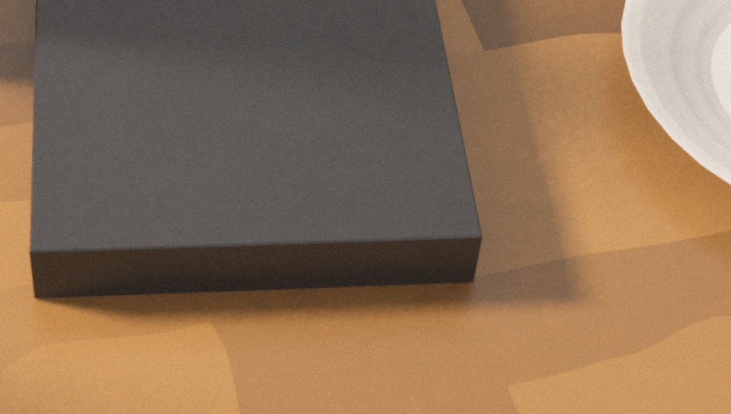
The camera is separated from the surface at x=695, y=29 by 88.6cm.
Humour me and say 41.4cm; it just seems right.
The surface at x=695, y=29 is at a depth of 88.6cm.
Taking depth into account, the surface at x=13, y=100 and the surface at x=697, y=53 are 34.6cm apart.
